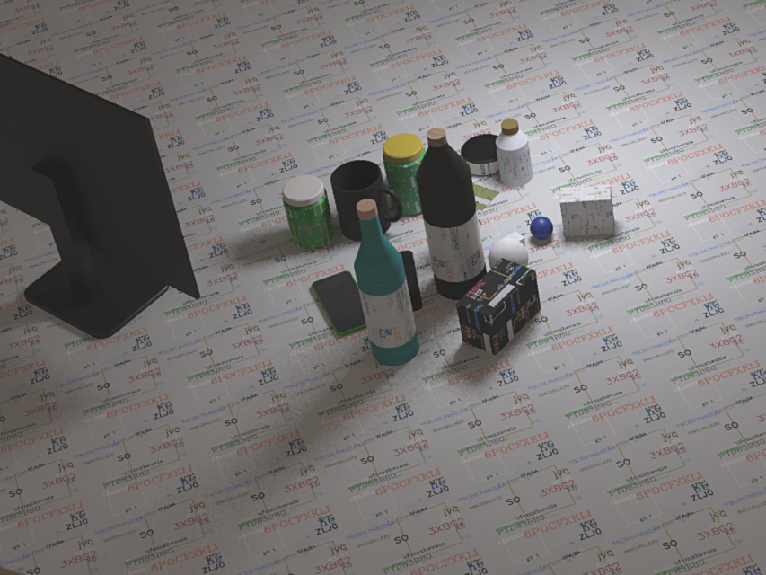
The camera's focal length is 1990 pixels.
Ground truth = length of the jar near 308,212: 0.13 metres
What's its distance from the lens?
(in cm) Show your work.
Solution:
Physical size ≈ 13.0 cm (your figure)
Edges: (300, 176), (316, 247)
Size in the image = sqrt((316 - 300)^2 + (247 - 176)^2) = 73 px
Distance from the camera = focal length * physical size / size in the image = 1990 * 13.0 / 73 = 354.4 cm
